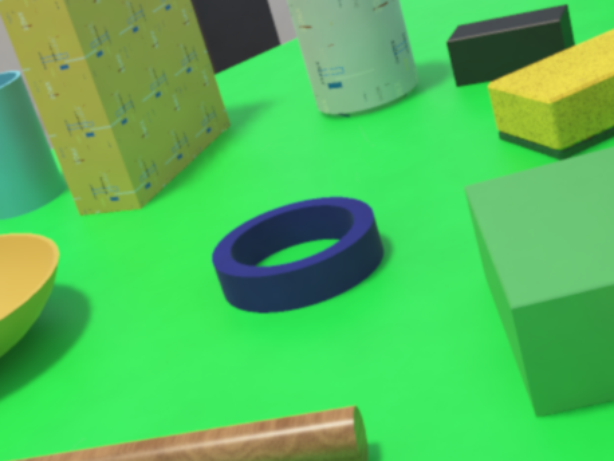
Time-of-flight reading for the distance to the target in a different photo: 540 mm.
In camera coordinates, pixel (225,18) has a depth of 1909 mm.
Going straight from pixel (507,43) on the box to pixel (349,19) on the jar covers 121 mm.
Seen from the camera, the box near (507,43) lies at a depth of 857 mm.
